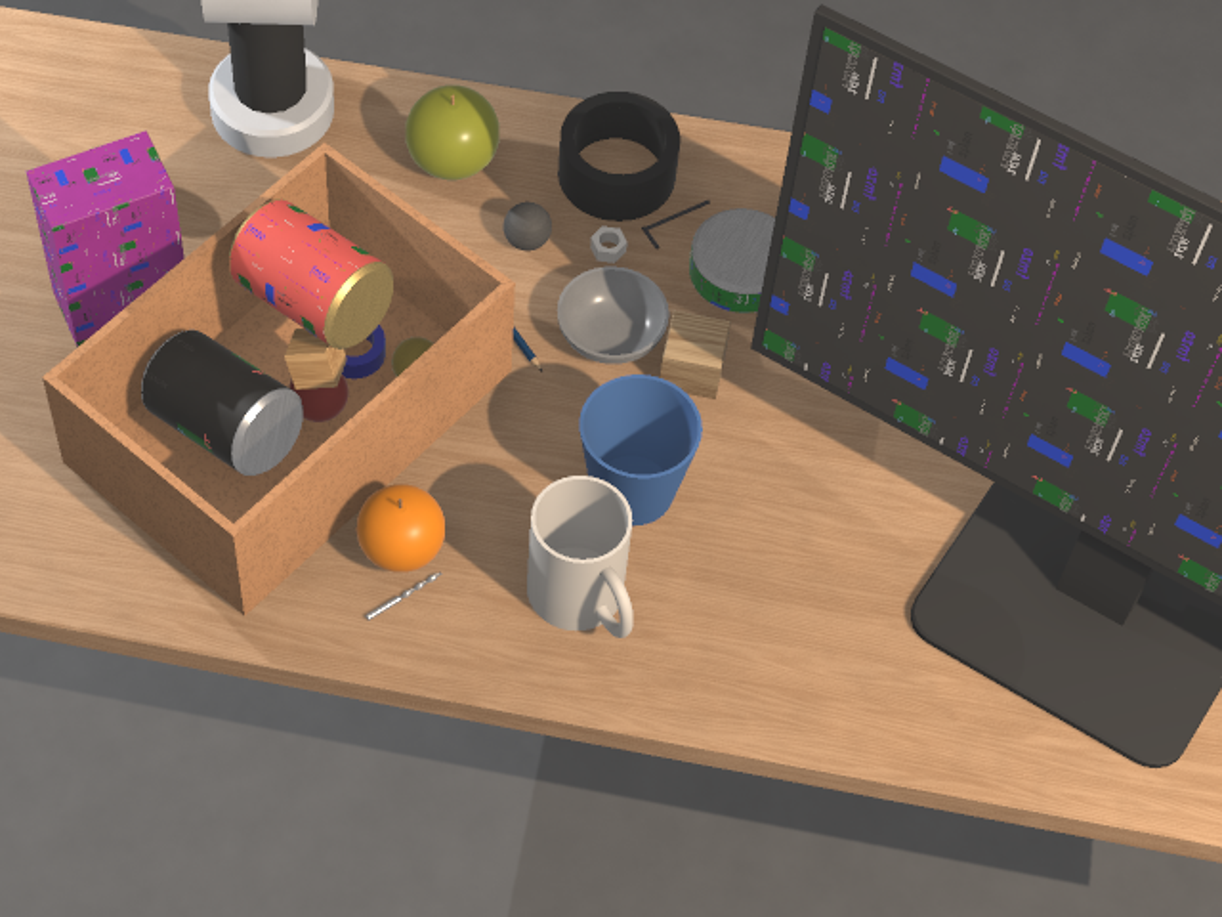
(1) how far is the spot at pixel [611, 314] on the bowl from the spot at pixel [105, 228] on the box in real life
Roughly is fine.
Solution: 0.4 meters
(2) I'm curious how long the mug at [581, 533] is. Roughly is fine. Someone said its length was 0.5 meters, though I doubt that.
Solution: 0.1 meters
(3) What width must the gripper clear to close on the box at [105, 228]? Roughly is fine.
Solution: 0.1 meters
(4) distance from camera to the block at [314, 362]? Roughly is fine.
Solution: 1.9 meters
